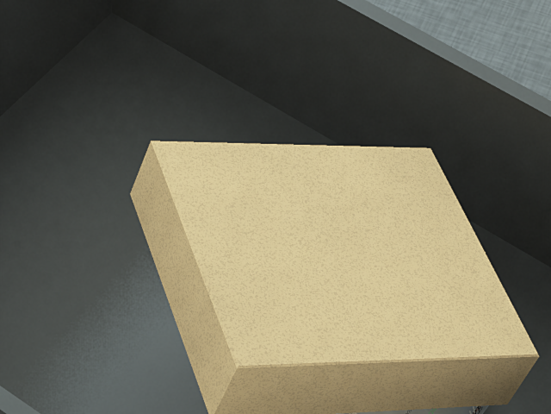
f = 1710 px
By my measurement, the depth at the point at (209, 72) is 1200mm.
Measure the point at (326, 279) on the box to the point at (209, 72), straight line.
~321mm

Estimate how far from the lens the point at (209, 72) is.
1200mm

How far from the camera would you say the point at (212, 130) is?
~1169mm

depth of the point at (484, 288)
~956mm

